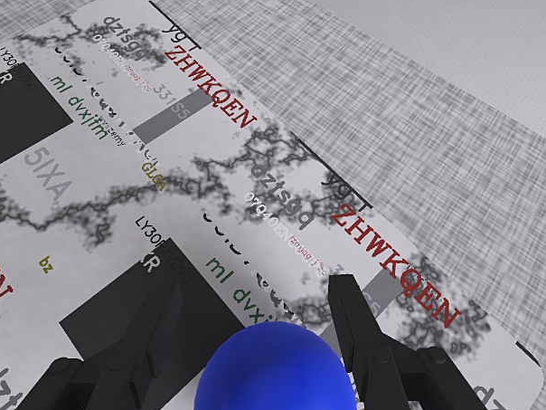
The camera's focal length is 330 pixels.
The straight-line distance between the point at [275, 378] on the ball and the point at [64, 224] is 6 inches.
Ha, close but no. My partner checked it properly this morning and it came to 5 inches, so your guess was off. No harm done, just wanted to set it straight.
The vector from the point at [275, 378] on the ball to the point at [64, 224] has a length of 5 inches.
